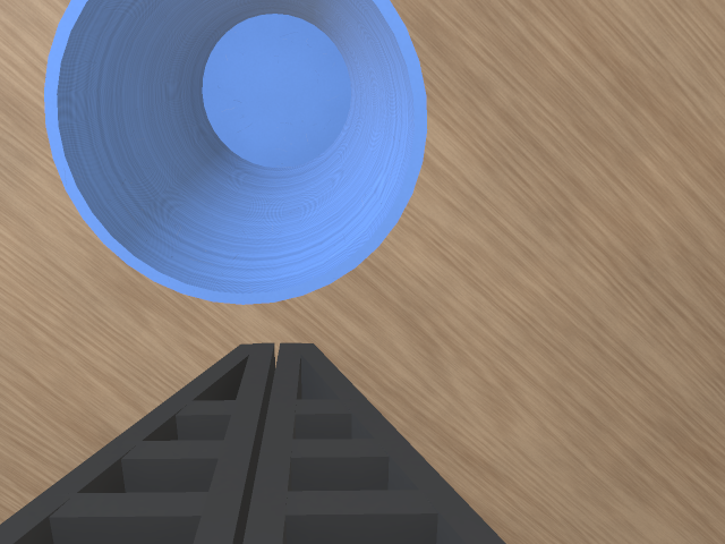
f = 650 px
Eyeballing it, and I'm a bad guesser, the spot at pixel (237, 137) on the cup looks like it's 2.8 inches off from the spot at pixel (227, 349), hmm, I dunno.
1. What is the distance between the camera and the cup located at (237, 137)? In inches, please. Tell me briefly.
Somewhere near 10 inches.
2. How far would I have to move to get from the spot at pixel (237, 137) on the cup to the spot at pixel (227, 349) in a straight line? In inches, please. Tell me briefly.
About 3.7 inches.
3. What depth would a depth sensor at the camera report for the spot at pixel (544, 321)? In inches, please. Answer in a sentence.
It's about 11.3 inches away.
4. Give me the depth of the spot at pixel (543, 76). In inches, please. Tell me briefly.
10 inches from the camera.
